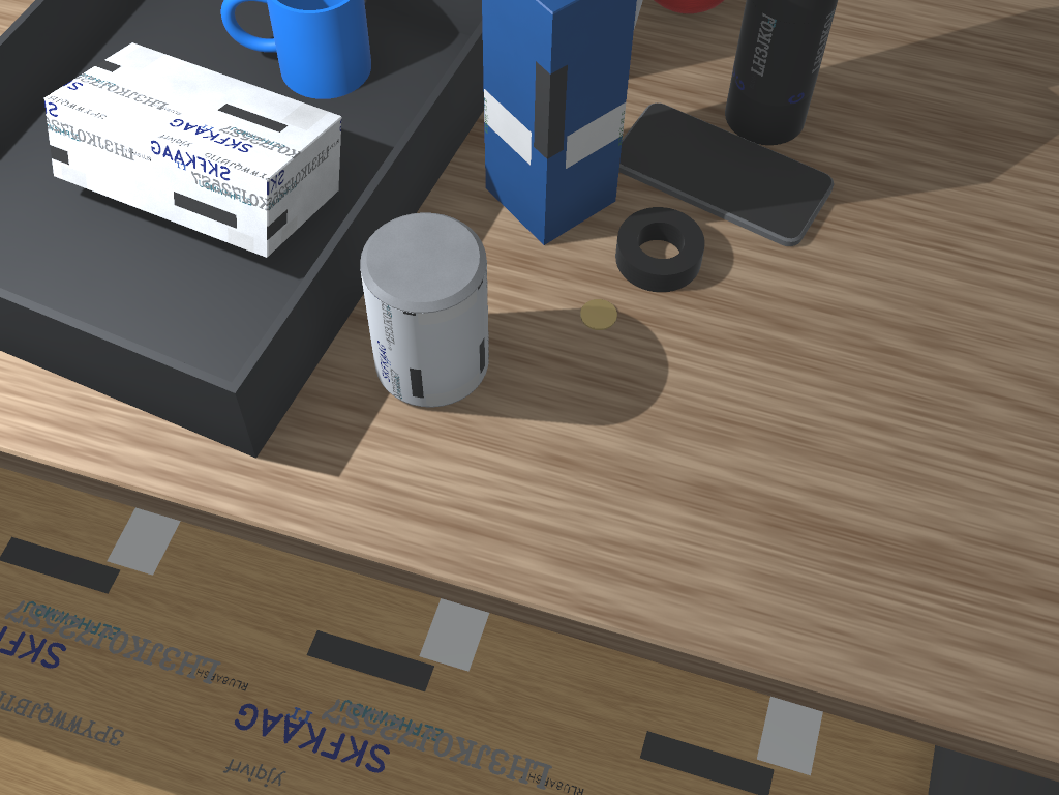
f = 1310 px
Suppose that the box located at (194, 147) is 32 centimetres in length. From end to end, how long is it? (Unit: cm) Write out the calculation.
True size ≈ 32.0 cm (as stated)
Answer: 32.0 cm
